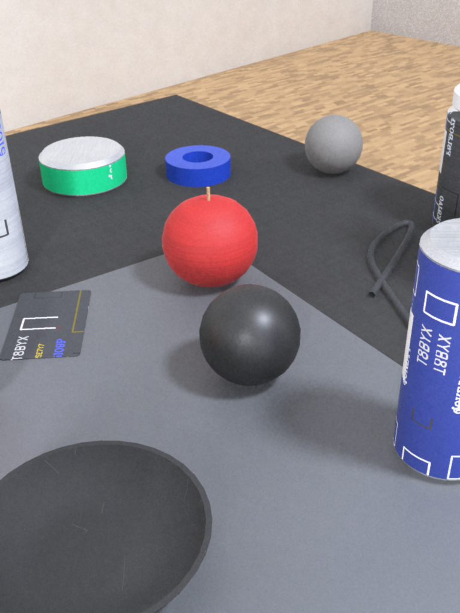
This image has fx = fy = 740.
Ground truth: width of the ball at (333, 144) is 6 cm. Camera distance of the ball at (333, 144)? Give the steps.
Real size ≈ 6.0 cm (your figure)
Endpoints: (305, 143), (362, 143)
Apparent size = 362 − 305 = 57 px
Depth = focal length × real size / apparent size = 740 × 6.0 / 57 = 77.9 cm
